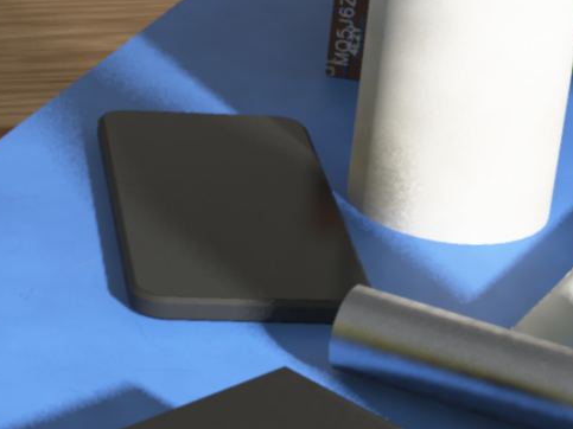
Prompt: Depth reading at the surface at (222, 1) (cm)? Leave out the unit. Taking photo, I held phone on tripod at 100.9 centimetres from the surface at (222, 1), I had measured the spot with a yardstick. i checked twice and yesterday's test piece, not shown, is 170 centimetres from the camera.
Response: 100.9

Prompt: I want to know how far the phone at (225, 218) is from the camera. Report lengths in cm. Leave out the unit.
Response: 77.4

